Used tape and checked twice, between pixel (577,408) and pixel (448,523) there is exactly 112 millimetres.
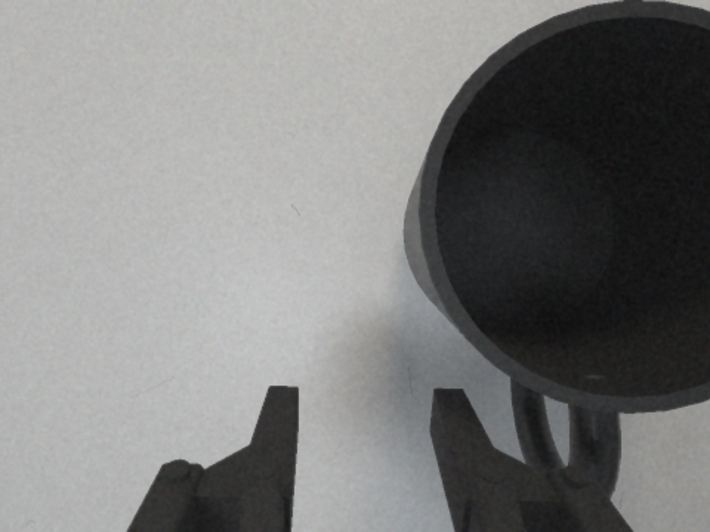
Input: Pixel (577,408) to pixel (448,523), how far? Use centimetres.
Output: 11.2 cm
